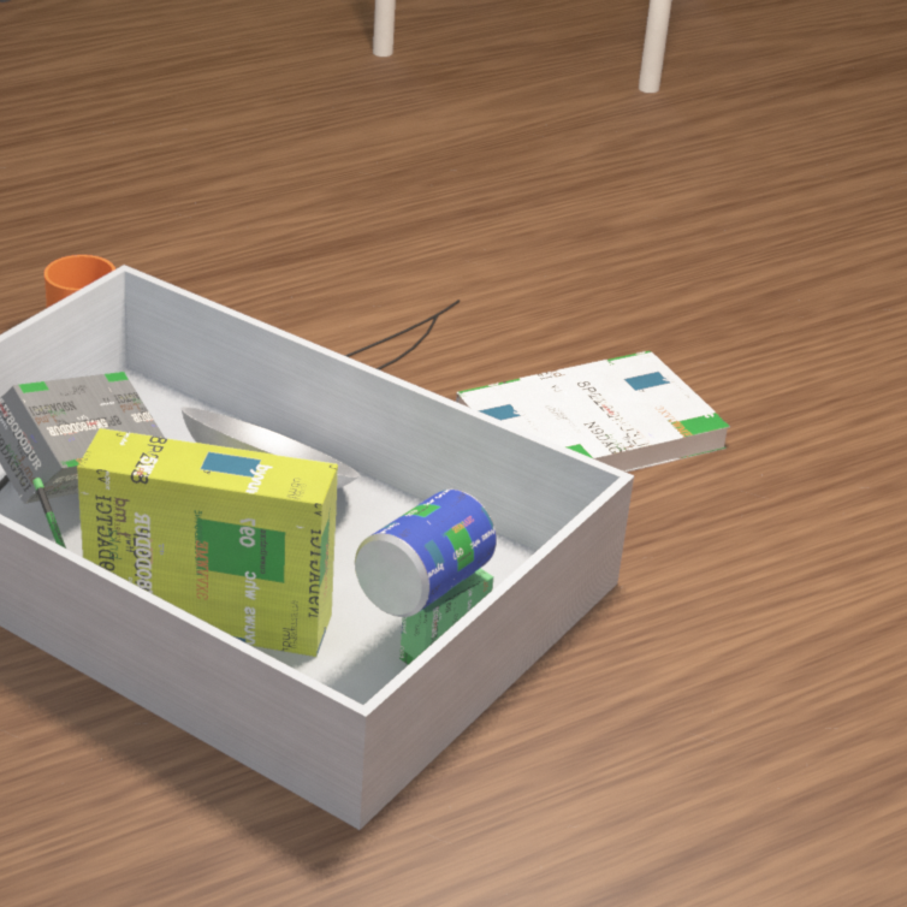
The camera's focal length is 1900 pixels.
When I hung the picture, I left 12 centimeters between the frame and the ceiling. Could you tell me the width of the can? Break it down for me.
Distance from the camera ≈ 155.0 cm
Endpoints: (402, 514), (449, 589)
Apparent size = √((449 - 402)² + (589 - 514)²) = 89 px
True size = distance from the camera · apparent size / focal length = 155.0 · 89 / 1900 = 7.3 cm
